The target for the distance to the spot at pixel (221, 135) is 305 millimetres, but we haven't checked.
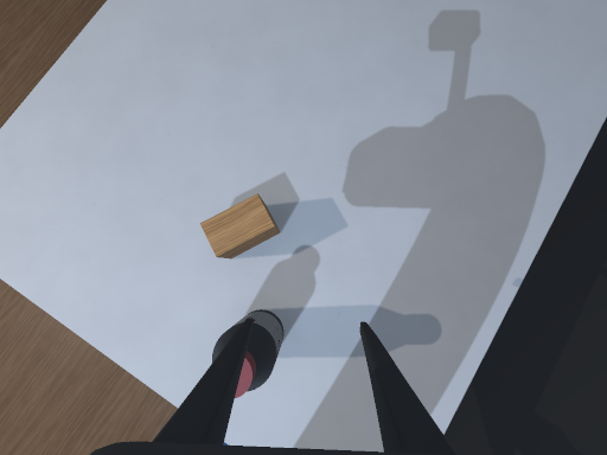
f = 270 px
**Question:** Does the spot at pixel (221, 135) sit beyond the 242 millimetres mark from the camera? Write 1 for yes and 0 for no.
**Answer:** 1

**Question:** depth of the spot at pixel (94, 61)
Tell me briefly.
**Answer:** Roughly 360 millimetres.

